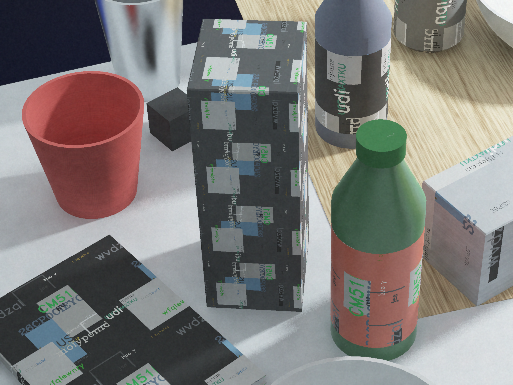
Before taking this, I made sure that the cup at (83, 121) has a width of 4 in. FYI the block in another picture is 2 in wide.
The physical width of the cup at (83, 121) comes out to 4 in.
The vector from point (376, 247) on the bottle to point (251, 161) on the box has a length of 5 in.
